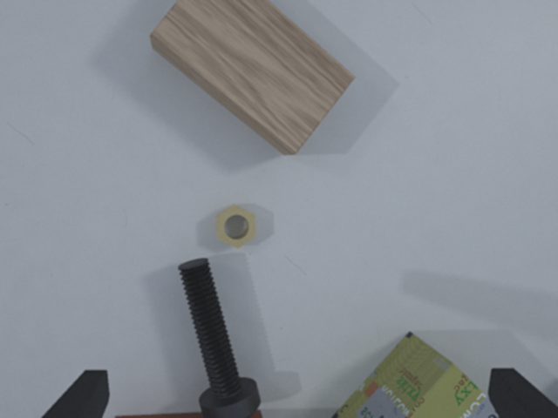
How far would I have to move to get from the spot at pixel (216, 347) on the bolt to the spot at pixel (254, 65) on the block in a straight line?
around 137 mm
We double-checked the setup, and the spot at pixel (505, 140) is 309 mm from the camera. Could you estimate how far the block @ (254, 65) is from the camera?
around 249 mm
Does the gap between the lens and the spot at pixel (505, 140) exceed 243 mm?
yes
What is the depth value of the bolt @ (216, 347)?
around 268 mm
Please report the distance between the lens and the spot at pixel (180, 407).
around 288 mm
